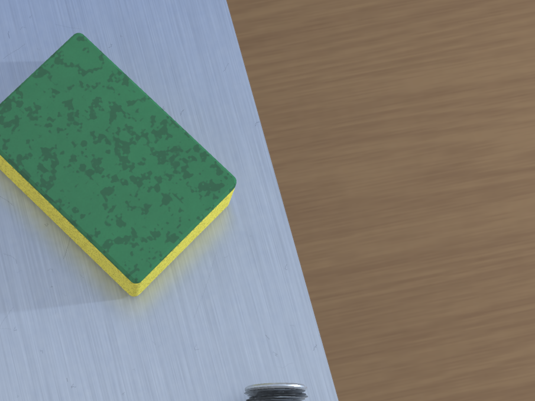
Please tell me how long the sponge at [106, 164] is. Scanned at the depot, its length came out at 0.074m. 0.074m.
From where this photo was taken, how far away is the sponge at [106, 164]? 0.467m.
